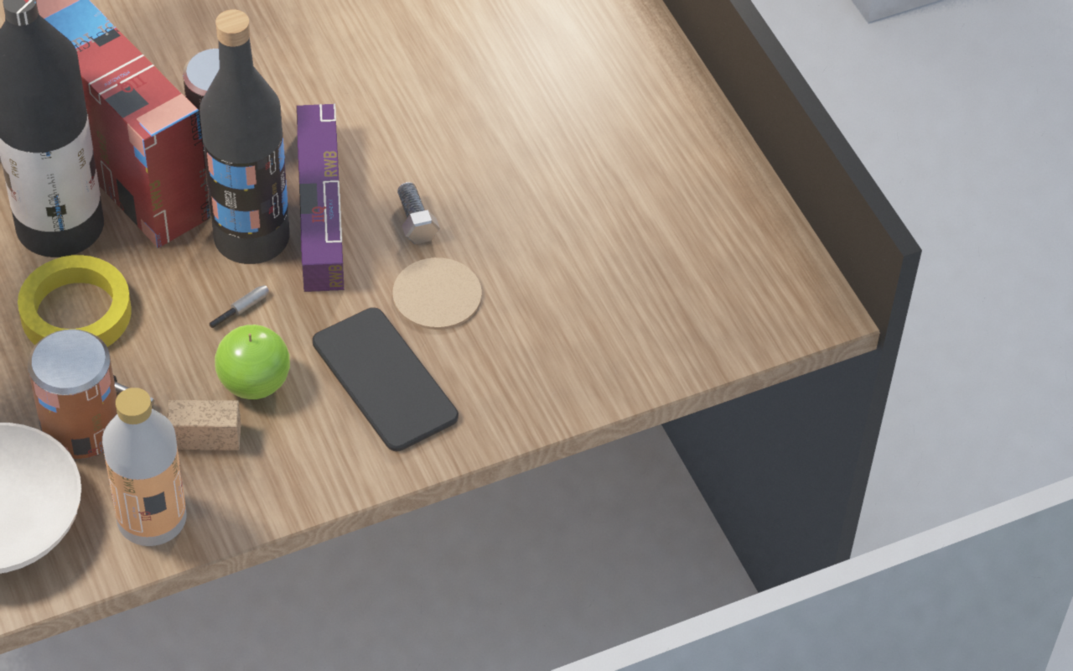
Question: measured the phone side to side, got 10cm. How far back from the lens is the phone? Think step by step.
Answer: True size = 10.0 cm, as given
Edge pixels: (354, 401), (416, 355)
Size in the image = sqrt((416 - 354)**2 + (401 - 355)**2) = 77 px
Focal length ~ 2560 px
Distance = focal length * true size / size in the image = 2560 * 10.0 / 77 = 332.5 cm
